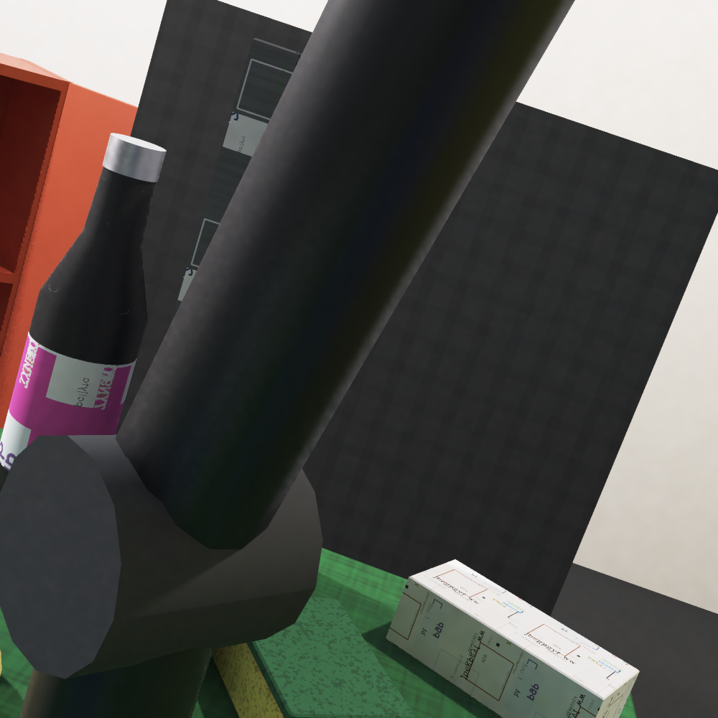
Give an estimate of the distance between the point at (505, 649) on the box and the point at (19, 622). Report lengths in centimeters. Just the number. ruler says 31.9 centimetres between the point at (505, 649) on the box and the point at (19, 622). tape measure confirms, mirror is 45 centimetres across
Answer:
31.9
